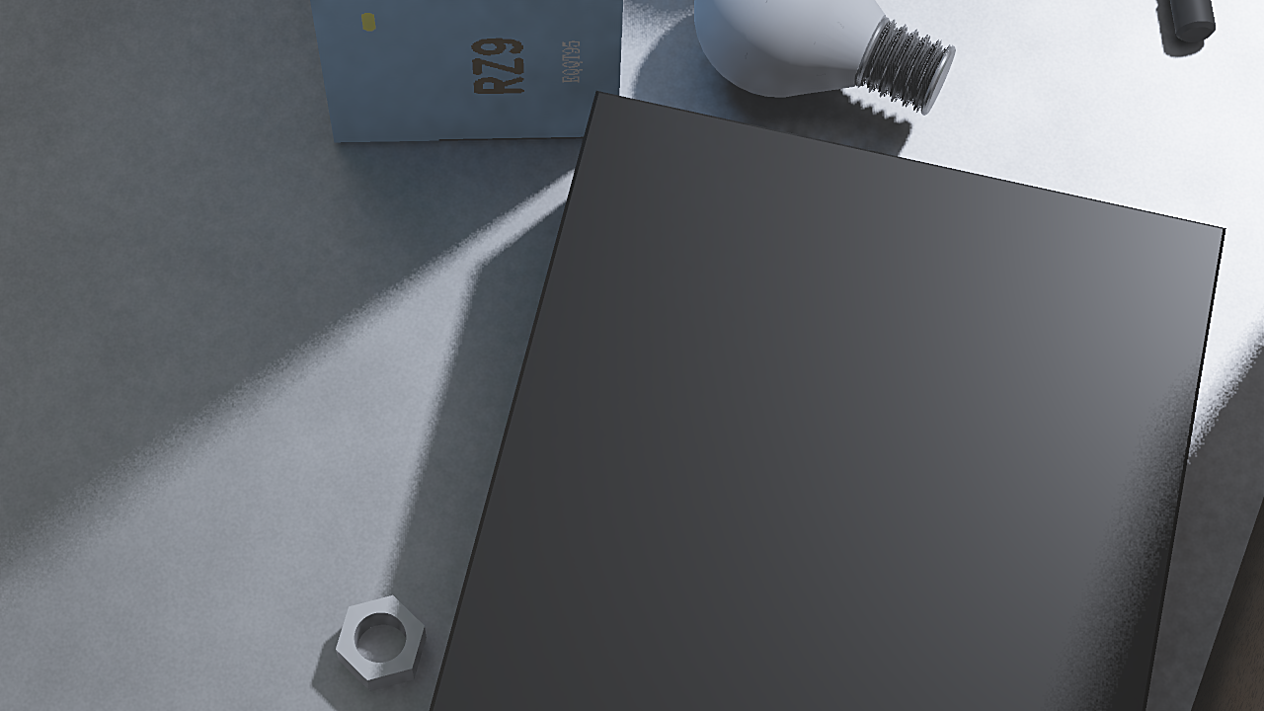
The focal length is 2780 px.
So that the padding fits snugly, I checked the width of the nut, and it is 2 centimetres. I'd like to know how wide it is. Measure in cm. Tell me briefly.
Edge to edge, the nut spans 2 centimetres.

